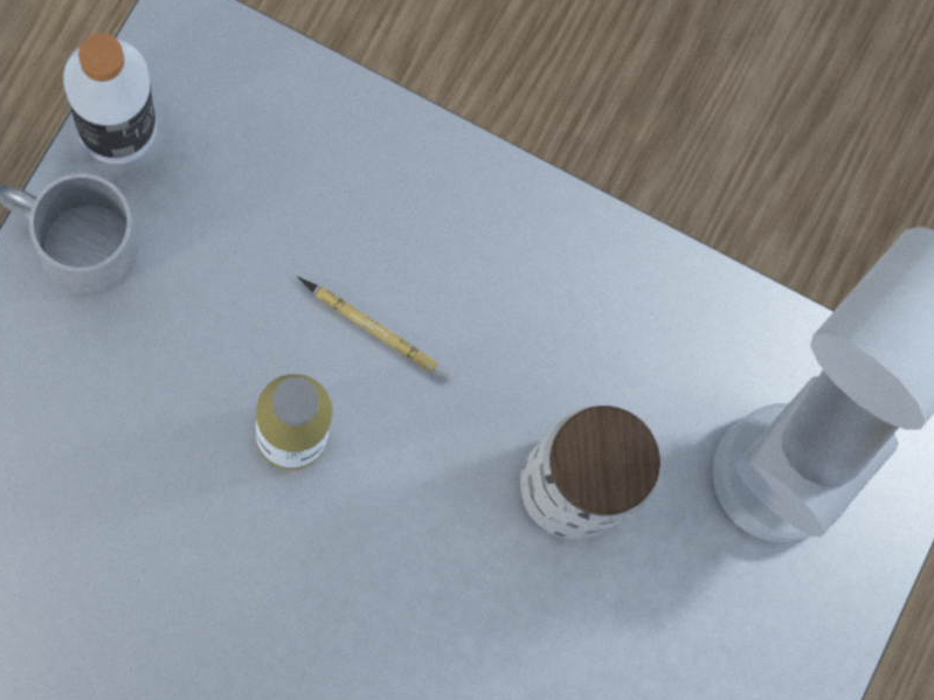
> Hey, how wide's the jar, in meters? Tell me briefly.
The jar measures 0.07 m across.
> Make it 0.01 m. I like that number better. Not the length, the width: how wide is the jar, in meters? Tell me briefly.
Width-wise, the jar comes in at 0.07 m.
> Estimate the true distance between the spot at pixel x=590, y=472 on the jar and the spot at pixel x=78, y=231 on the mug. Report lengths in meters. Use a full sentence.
The Euclidean distance from the spot at pixel x=590, y=472 on the jar to the spot at pixel x=78, y=231 on the mug measures 0.42 m.
